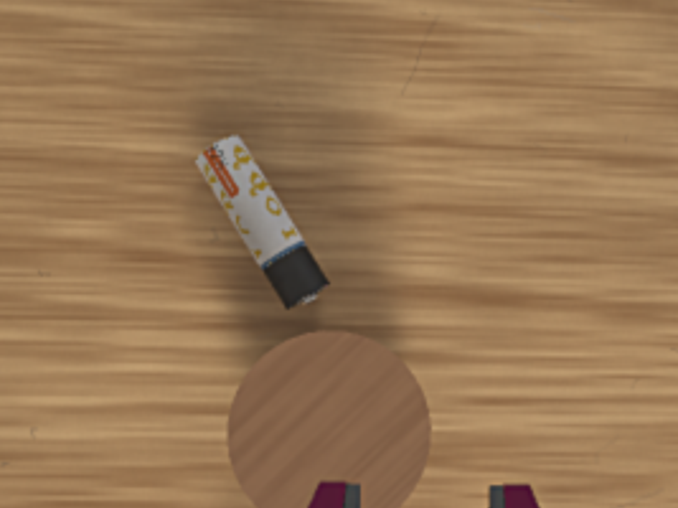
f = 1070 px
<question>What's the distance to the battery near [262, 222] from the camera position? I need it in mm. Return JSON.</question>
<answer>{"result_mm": 298}</answer>
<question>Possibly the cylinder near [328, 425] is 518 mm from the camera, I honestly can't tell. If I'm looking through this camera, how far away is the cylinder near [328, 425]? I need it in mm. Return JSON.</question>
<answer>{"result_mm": 243}</answer>
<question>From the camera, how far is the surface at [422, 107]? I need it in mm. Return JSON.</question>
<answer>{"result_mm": 316}</answer>
